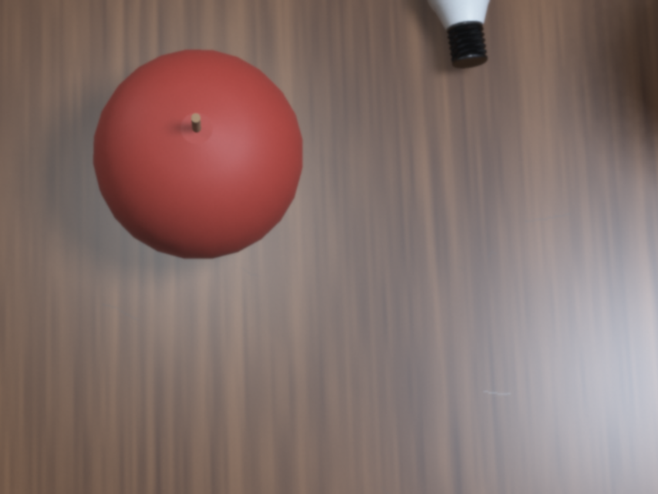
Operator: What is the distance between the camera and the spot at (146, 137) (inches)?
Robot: 14.3
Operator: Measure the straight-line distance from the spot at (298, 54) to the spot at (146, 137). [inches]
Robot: 3.3
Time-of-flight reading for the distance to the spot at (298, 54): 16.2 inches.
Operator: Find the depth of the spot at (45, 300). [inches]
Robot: 15.4
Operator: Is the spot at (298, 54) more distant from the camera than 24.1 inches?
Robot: No
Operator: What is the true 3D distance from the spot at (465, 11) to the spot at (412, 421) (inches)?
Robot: 4.9
